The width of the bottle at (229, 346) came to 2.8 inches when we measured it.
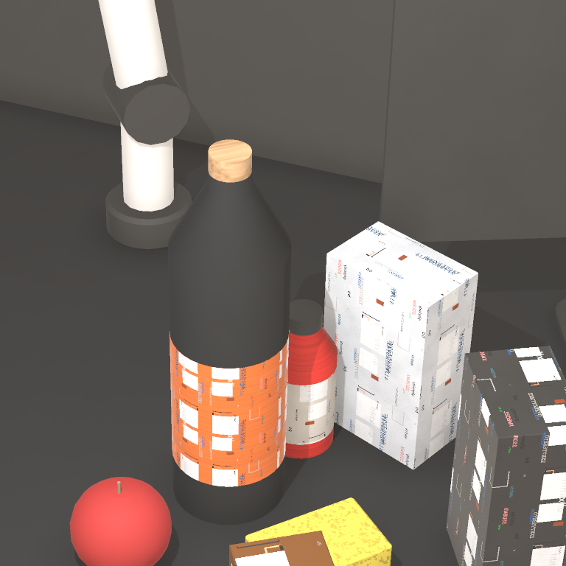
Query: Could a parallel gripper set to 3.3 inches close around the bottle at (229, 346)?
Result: Yes
